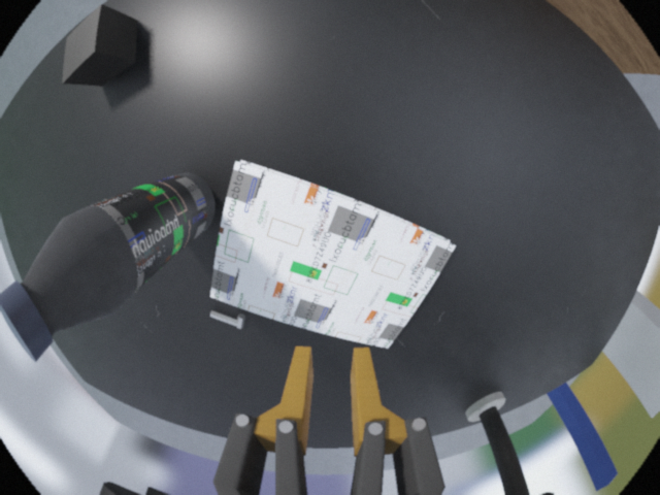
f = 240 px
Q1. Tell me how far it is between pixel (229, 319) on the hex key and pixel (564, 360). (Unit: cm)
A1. roughly 71.8 centimeters

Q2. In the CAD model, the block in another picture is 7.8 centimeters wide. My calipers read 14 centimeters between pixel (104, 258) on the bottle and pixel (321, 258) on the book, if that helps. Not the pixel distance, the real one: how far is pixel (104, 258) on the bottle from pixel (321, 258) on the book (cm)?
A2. 14 centimeters

